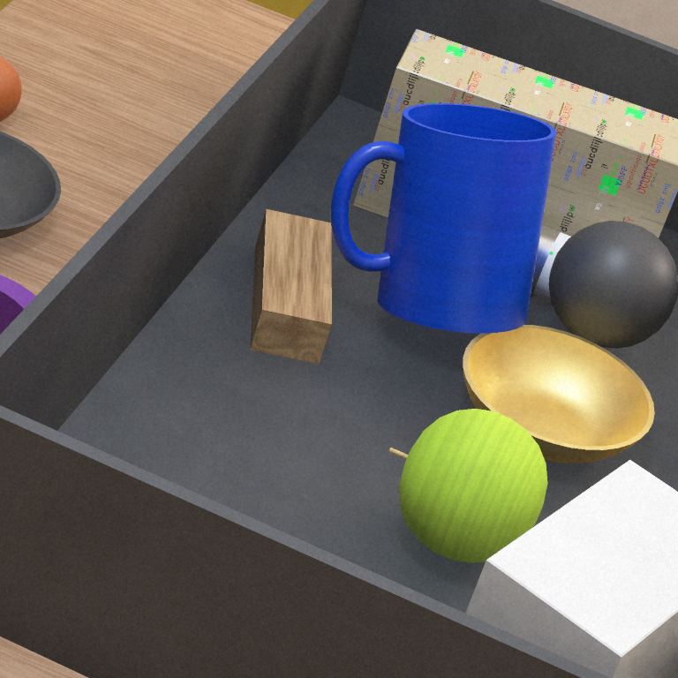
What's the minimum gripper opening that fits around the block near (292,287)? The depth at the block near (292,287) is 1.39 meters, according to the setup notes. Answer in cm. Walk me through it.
Distance from the camera ≈ 139.0 cm (from the question)
Edges: (254, 284), (331, 288)
Size in the image = √((331 - 254)² + (288 - 284)²) = 77 px
Focal length ≈ 2320 px
Real size = distance from the camera · size in the image / focal length = 139.0 · 77 / 2320 = 4.6 cm
